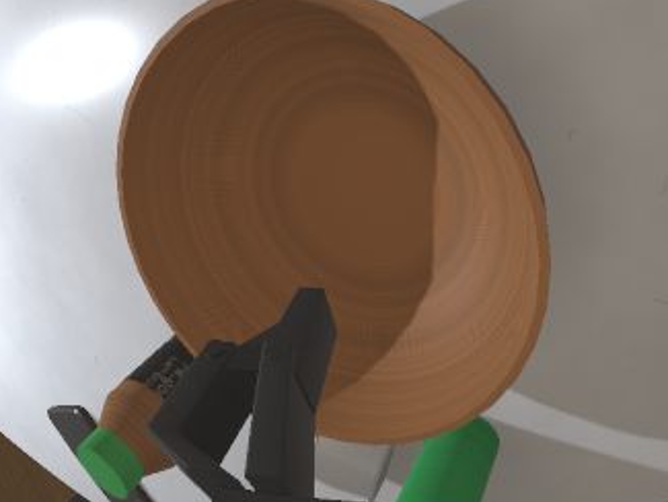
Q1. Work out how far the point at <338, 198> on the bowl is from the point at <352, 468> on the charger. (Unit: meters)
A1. 0.126 metres.

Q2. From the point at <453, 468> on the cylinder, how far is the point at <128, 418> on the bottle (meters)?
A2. 0.141 metres.

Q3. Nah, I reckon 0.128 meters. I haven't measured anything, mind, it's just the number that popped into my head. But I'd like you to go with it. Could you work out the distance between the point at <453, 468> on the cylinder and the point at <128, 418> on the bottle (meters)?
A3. 0.141 metres.

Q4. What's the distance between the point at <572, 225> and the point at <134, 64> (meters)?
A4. 0.204 metres.

